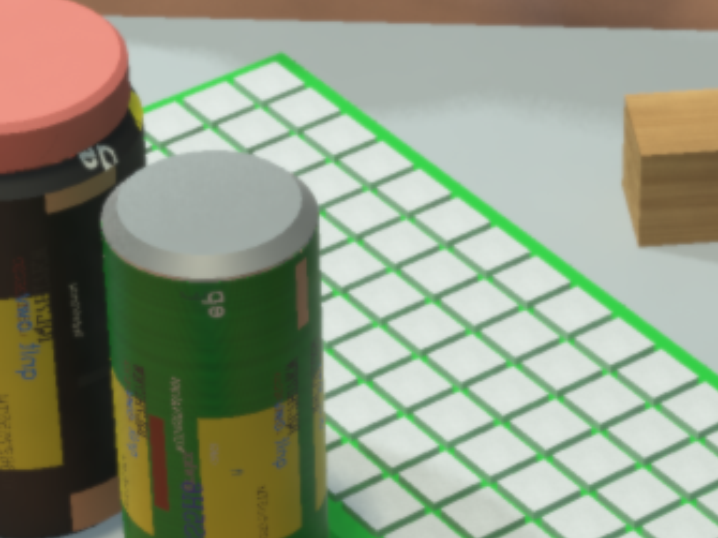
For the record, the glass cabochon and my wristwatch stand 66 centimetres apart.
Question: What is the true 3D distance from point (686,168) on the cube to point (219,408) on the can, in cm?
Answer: 24.3 centimetres

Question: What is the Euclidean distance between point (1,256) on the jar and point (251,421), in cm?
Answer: 8.4 centimetres

